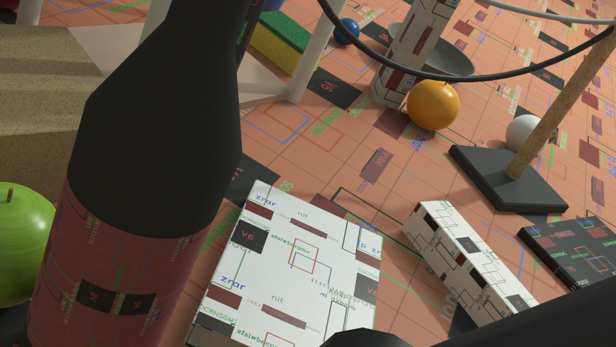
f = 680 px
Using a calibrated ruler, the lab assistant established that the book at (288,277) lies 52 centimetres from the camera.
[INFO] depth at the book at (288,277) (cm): 52
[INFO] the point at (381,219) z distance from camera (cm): 68
